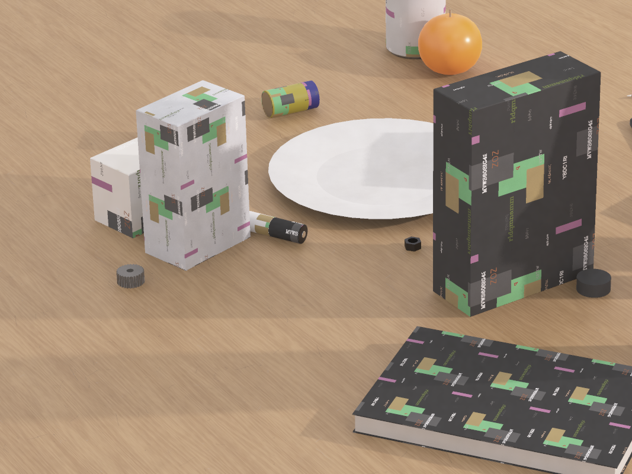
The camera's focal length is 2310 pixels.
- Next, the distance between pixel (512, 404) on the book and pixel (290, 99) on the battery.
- Roughly 0.7 m.
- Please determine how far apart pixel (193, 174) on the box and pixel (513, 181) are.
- Roughly 0.33 m.
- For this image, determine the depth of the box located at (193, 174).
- Roughly 2.35 m.
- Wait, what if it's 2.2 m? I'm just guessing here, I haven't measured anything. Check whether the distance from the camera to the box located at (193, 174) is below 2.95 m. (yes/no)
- Yes.
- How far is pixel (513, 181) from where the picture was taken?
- Roughly 2.25 m.
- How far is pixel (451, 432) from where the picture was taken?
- Roughly 2.07 m.
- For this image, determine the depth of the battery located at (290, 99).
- Roughly 2.7 m.
